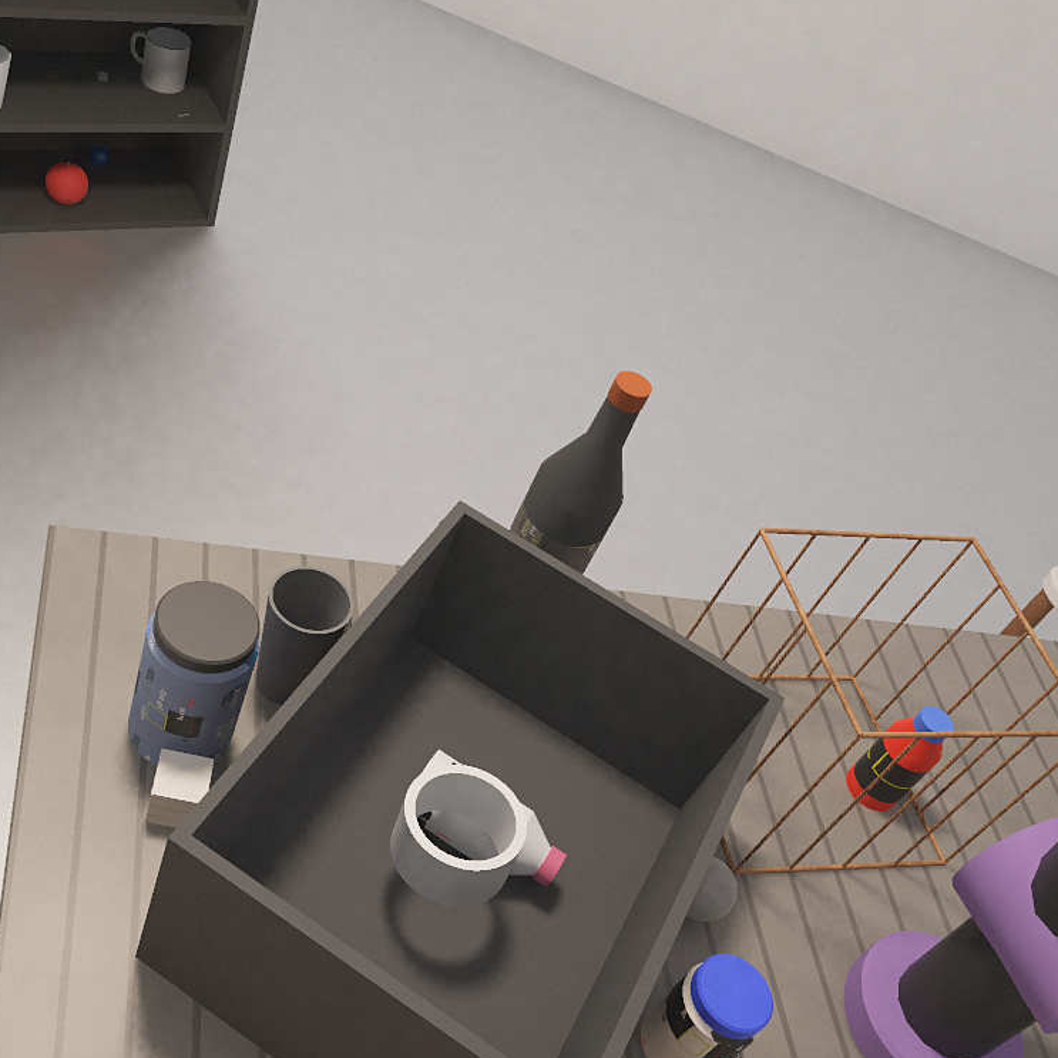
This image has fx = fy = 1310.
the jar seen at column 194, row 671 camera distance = 94.6 centimetres
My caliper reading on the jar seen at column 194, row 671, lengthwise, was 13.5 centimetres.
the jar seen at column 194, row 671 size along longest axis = 13.5 centimetres
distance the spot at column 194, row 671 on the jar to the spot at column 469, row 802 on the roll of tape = 23.5 centimetres
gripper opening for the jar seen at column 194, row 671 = 8.1 centimetres
